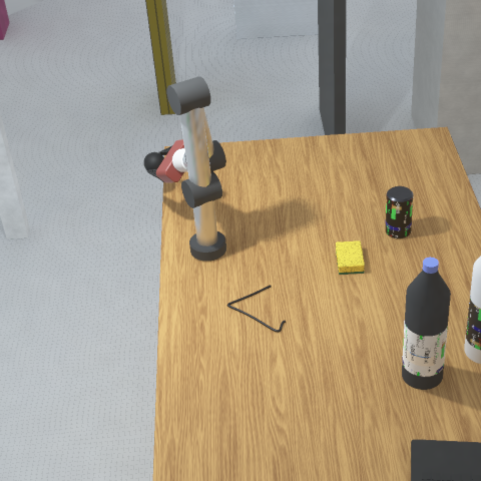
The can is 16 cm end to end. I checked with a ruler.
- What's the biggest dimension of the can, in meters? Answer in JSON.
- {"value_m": 0.16}
